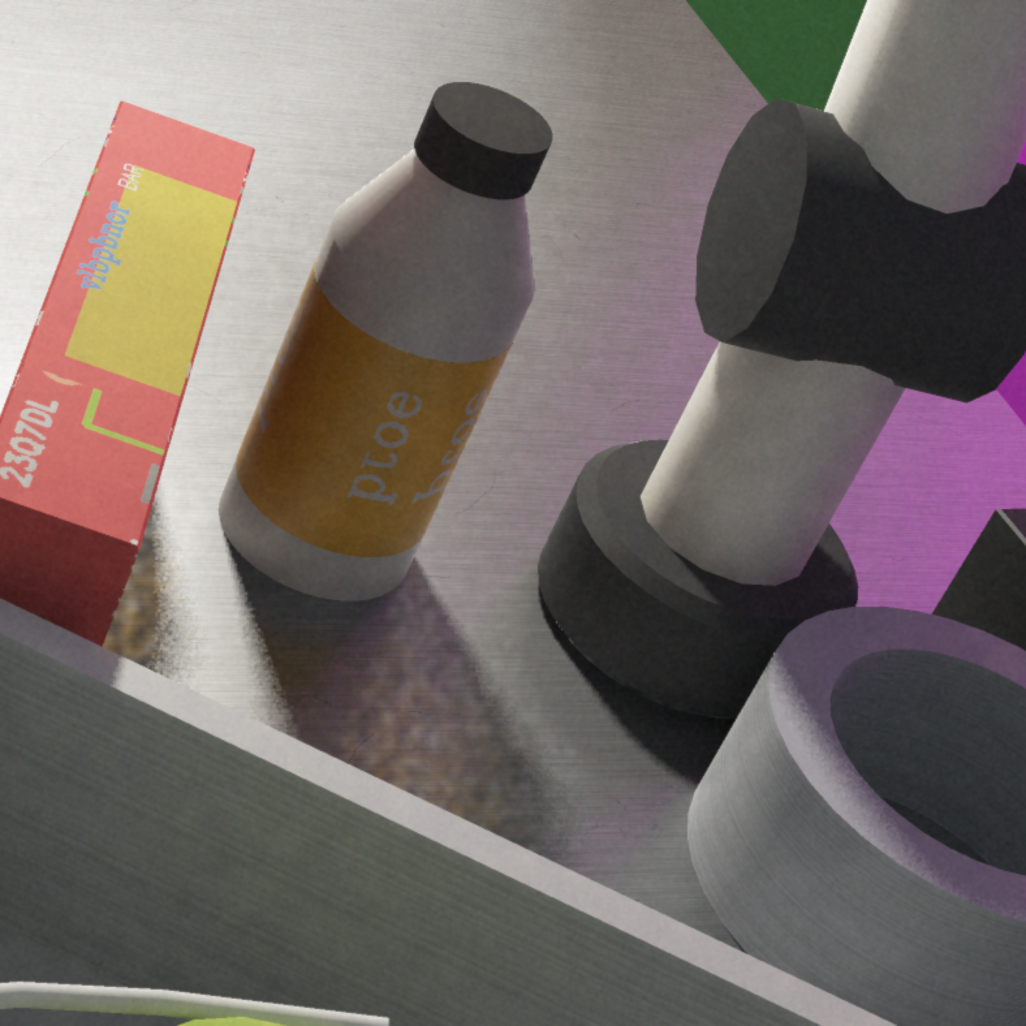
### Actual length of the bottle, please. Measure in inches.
about 5.4 inches

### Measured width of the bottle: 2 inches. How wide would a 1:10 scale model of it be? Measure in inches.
0.2 inches

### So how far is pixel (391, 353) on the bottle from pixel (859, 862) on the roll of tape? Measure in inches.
about 6.2 inches

